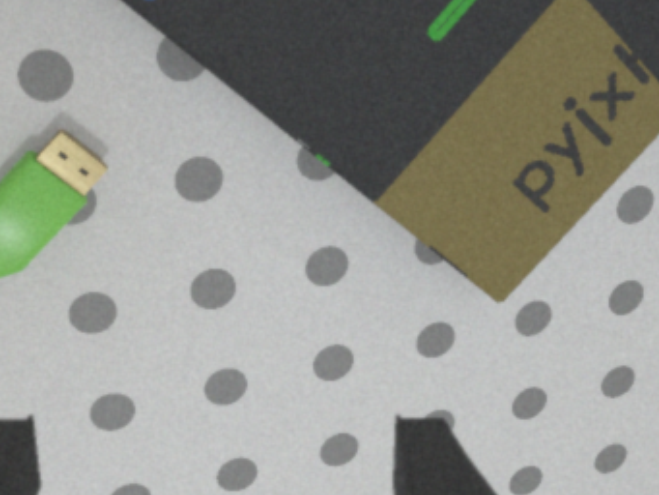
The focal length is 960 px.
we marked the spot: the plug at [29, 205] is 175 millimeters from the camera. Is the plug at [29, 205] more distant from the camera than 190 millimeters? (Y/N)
N

